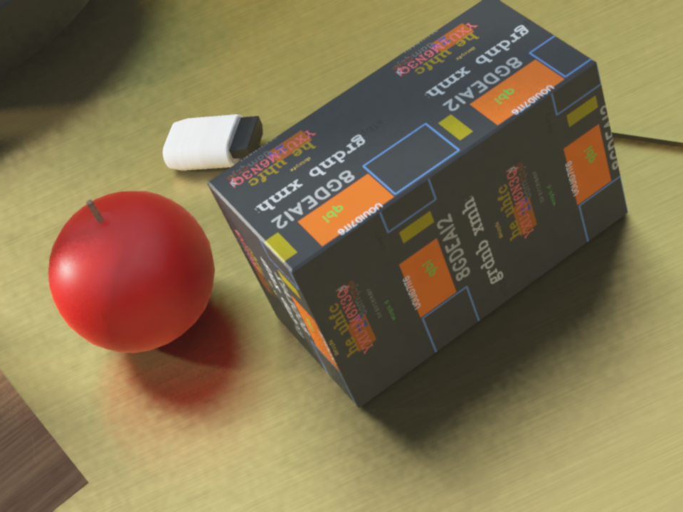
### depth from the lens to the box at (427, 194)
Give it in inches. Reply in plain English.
17.4 inches.

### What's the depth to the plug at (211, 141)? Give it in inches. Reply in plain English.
Approximately 23 inches.

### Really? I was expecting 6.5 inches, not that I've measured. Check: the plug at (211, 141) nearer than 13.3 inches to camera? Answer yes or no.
No

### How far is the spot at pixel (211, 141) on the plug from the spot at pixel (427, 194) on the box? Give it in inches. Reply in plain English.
About 6.7 inches, straight-line.

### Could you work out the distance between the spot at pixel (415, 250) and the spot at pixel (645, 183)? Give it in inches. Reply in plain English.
The distance is about 4.4 inches.

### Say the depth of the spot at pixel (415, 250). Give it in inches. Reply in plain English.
Maybe 17.8 inches.

